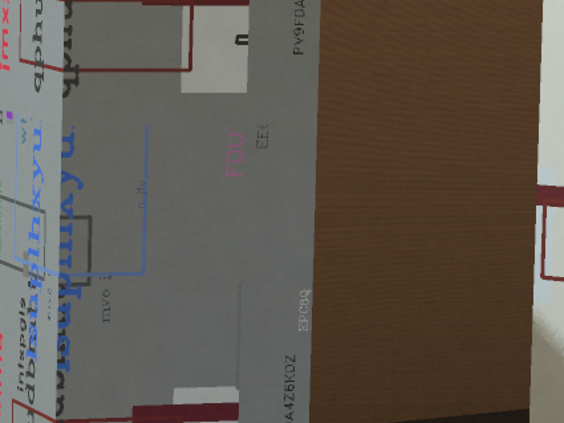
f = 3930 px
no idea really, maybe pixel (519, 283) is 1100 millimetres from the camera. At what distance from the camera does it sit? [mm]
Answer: 3756 millimetres from the camera.
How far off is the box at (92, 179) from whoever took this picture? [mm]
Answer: I'd say 826 millimetres.
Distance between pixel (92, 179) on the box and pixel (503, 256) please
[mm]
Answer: Somewhere around 2934 millimetres.
